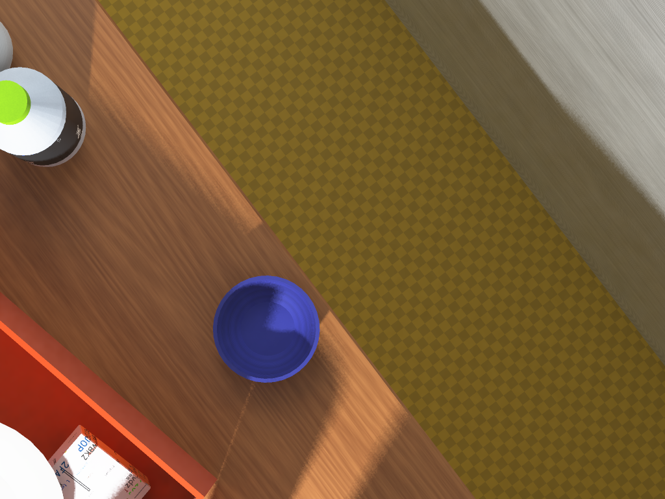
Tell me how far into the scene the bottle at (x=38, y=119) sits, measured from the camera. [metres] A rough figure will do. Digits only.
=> 1.11
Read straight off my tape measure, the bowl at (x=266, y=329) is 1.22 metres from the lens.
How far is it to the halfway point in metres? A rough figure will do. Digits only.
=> 0.61
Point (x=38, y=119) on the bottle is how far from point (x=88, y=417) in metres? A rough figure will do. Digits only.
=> 0.25
